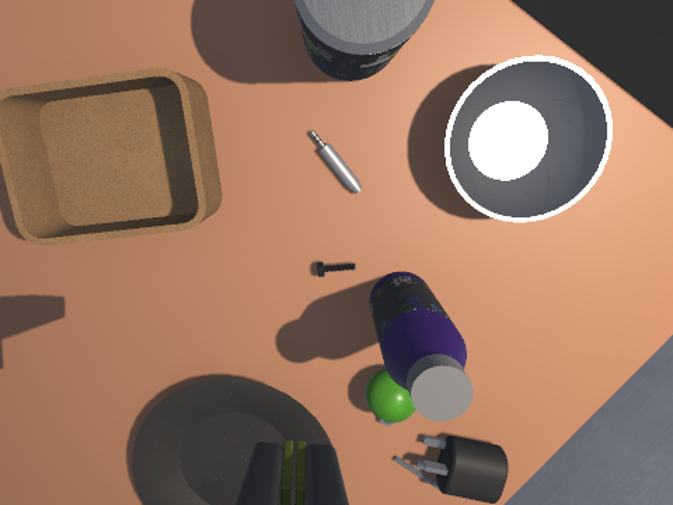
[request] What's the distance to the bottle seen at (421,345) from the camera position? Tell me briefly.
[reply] About 264 millimetres from the camera.
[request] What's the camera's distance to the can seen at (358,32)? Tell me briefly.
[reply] The depth is 222 millimetres.
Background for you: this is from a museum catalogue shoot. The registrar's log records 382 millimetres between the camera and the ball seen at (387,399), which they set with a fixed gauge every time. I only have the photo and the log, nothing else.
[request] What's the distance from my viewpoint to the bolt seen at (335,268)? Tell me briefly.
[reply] Depth: 391 millimetres.
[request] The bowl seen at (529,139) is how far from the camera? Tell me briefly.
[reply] The camera is 375 millimetres from the bowl seen at (529,139).
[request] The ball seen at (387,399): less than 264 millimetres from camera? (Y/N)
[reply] N
